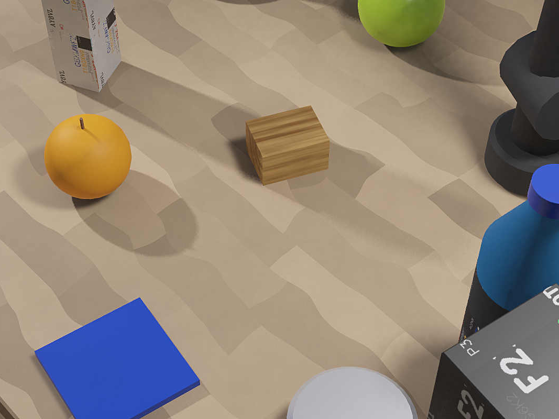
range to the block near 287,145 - 0.849 metres
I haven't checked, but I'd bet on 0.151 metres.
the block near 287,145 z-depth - 0.849 metres
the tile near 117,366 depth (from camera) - 0.746 metres
